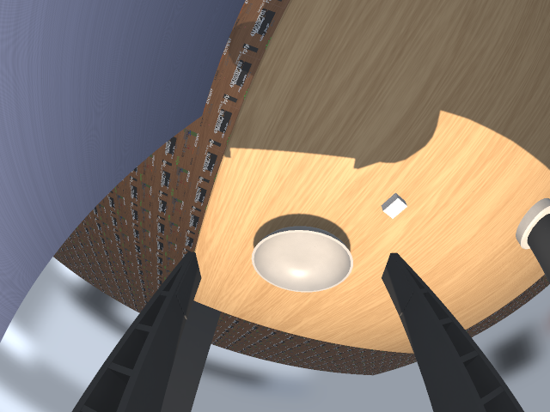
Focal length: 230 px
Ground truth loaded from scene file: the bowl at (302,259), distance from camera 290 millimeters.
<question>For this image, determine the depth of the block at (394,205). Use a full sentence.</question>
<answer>Along the camera's viewing axis, the block at (394,205) is 210 millimeters out.</answer>
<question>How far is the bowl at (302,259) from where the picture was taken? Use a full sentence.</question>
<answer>The camera sees the bowl at (302,259) at a depth of 290 millimeters.</answer>
